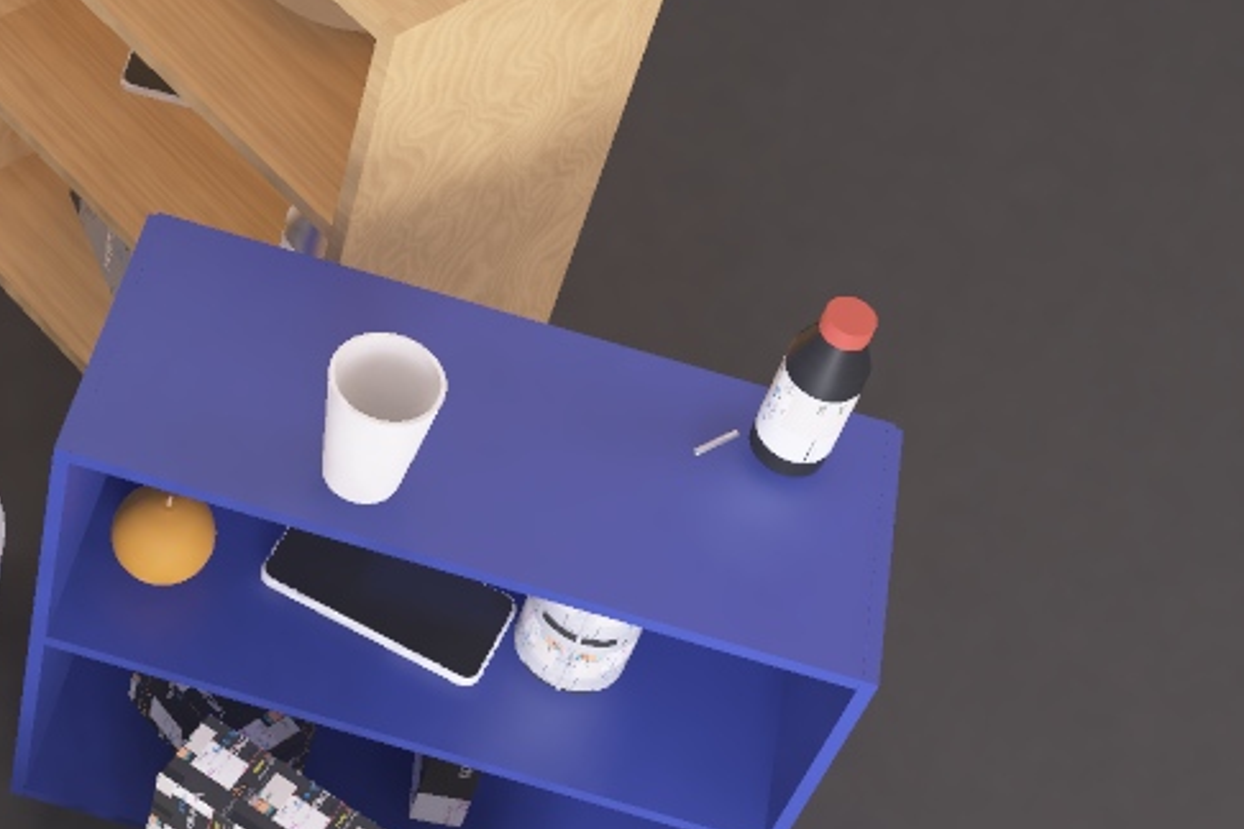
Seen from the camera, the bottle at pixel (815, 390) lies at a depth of 1.41 metres.
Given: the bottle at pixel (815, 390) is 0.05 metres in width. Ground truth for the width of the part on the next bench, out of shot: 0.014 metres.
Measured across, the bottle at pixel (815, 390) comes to 0.05 metres.
